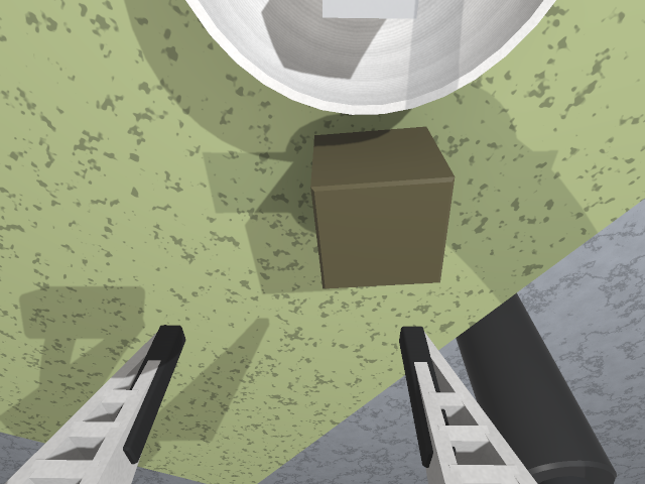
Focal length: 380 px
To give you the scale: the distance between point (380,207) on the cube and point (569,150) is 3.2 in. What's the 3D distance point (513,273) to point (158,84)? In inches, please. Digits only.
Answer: 6.3
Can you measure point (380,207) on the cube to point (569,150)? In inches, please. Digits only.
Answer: 3.2
